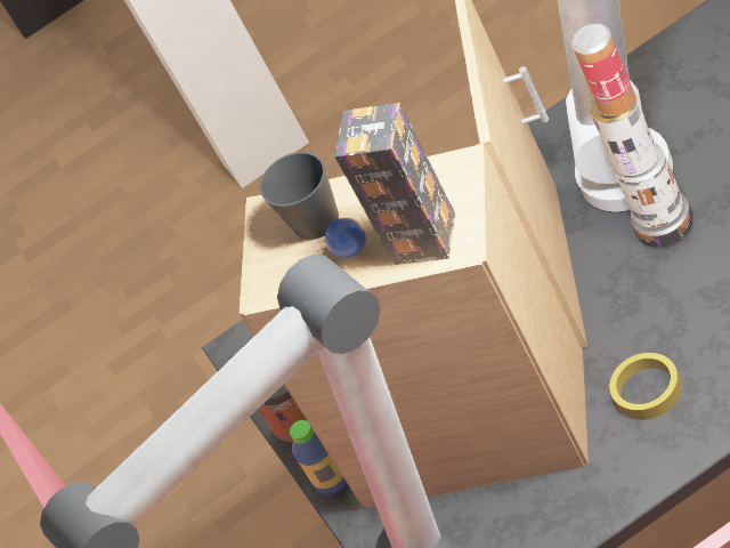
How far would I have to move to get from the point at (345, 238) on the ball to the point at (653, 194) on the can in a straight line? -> 0.6 m
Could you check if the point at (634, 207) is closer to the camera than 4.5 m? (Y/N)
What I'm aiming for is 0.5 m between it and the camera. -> Y
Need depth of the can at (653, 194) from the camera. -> 3.4 m
